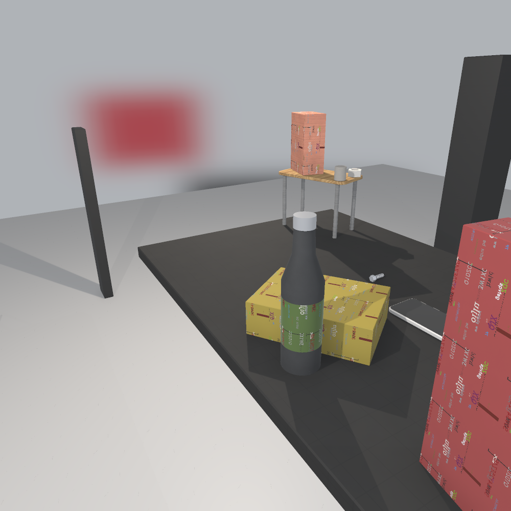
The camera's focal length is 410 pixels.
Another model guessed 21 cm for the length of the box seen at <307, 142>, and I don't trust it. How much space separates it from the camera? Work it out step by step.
Actual size ≈ 16.1 cm
Endpoints: (307, 175), (308, 111)
Size in the image = √((308 − 307)² + (175 − 111)²) = 64 px
Depth = focal length × actual size / size in the image = 410 × 16.1 / 64 = 103.1 cm
